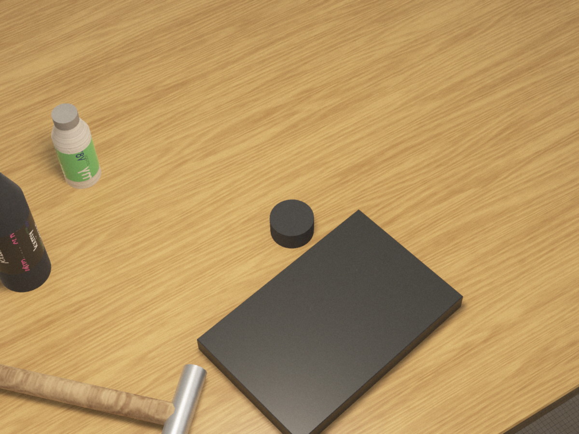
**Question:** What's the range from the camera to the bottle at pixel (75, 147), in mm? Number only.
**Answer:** 1207

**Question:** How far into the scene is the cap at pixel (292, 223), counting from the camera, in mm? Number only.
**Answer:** 1204

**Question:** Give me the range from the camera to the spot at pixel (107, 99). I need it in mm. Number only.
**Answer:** 1354

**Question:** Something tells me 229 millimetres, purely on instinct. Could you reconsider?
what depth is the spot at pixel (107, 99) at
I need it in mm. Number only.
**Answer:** 1354

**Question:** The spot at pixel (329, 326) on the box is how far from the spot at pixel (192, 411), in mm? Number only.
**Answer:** 175

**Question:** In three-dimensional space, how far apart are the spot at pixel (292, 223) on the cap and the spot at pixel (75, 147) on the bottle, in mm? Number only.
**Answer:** 269

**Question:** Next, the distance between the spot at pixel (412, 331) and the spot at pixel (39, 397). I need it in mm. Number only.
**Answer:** 410

